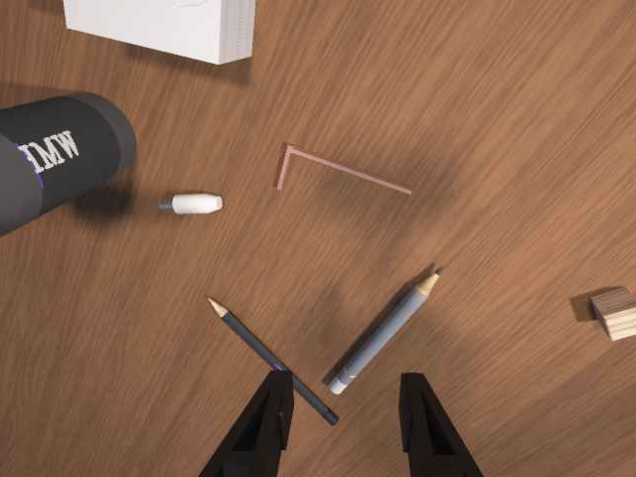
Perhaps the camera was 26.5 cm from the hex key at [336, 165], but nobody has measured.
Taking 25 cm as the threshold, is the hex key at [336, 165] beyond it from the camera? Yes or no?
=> no
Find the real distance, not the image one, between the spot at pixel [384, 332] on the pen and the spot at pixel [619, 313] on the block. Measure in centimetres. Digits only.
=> 13.3
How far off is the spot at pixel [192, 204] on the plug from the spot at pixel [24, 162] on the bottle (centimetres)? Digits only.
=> 7.9
